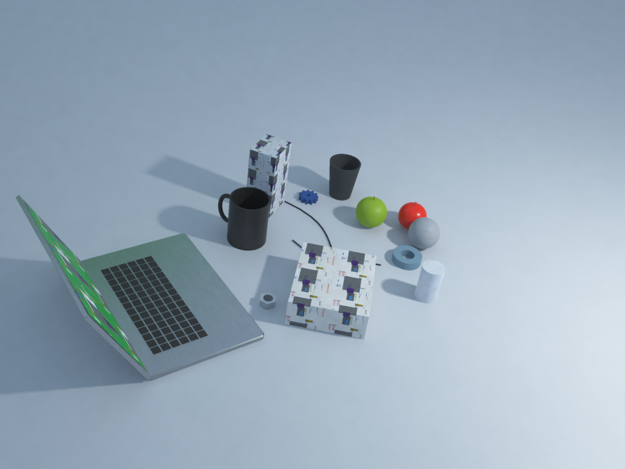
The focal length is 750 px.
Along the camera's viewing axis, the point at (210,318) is 1.47 m out.
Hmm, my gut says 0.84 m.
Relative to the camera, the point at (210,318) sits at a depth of 1.47 m.
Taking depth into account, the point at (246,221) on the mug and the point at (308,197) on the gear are 0.27 m apart.
